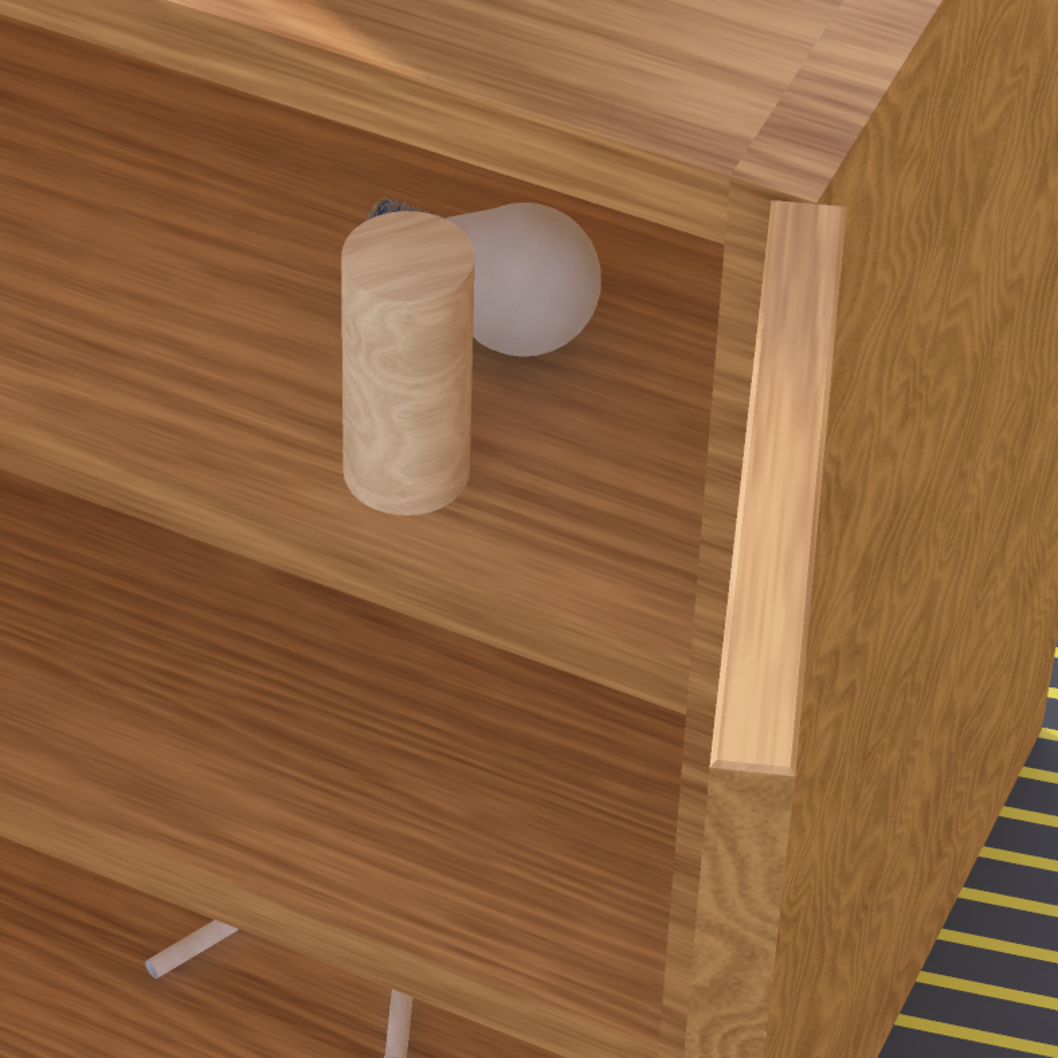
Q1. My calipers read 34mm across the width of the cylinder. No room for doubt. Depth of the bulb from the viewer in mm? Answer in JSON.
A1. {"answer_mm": 1143}

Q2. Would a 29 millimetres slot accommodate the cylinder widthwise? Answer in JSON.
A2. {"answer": false}

